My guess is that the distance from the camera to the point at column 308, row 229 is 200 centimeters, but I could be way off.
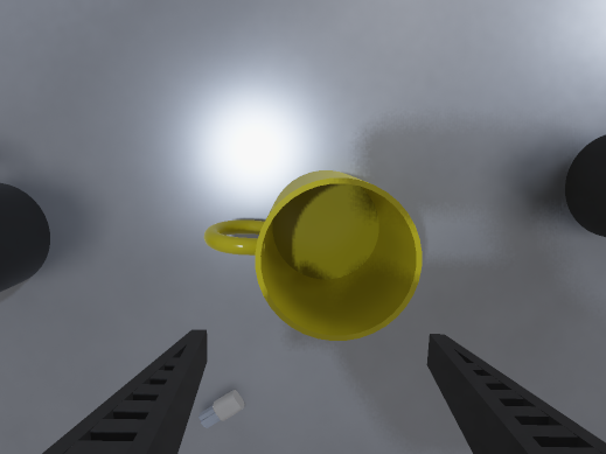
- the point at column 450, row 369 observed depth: 11.7 centimeters
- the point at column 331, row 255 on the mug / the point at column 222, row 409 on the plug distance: 15 centimeters
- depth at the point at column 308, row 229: 34.6 centimeters
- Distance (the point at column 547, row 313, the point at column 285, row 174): 23.6 centimeters
